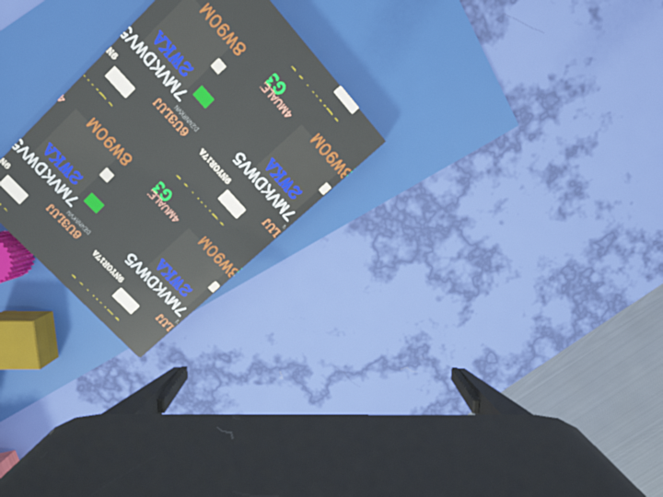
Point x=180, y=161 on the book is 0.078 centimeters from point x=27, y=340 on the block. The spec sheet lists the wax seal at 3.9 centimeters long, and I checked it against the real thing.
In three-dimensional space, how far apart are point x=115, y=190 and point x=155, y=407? ~15.6 centimeters
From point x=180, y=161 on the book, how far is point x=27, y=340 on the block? About 14.9 centimeters, going by the photo. Is 0.078 centimeters a typo?
